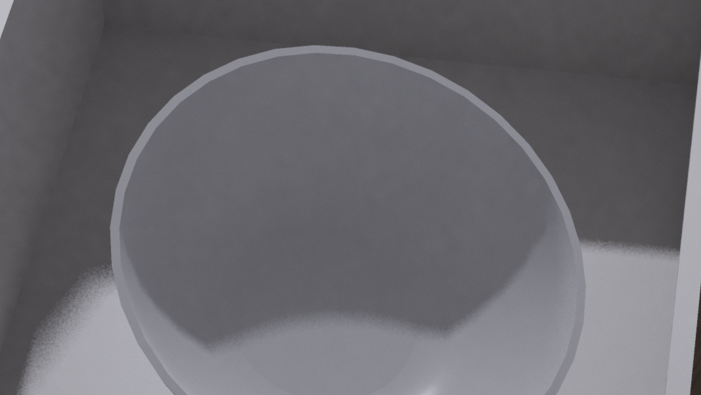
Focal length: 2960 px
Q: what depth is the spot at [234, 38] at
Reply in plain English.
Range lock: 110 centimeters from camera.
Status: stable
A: The camera is 110 centimeters from the spot at [234, 38].
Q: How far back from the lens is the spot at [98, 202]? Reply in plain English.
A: Depth: 104 centimeters.
